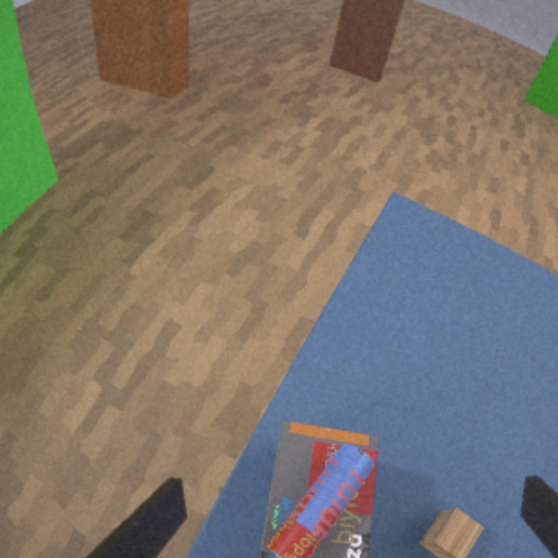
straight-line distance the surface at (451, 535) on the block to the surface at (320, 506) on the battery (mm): 108
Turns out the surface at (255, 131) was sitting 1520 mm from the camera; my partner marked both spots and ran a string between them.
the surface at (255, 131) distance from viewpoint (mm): 1520
